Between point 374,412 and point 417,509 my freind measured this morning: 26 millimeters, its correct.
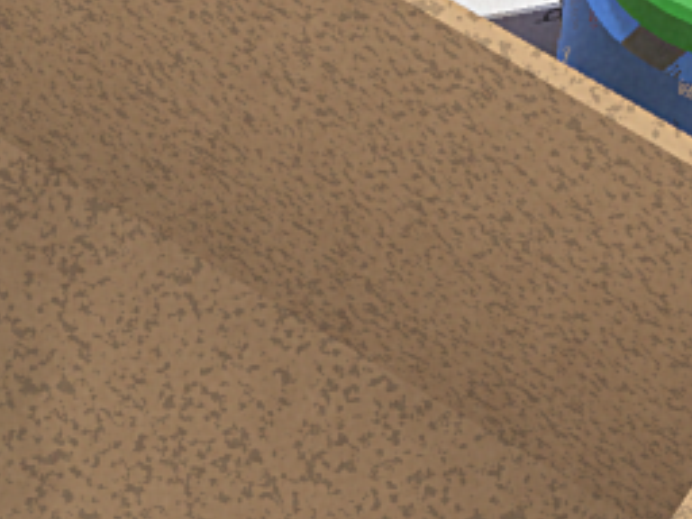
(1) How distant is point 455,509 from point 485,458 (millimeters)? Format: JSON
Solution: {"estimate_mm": 14}
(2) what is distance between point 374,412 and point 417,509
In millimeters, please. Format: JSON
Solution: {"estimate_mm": 26}
